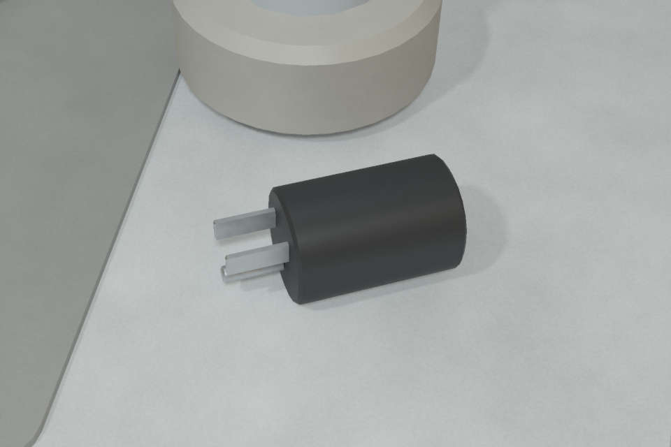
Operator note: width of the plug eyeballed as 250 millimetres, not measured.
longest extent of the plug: 63 millimetres
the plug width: 32 millimetres
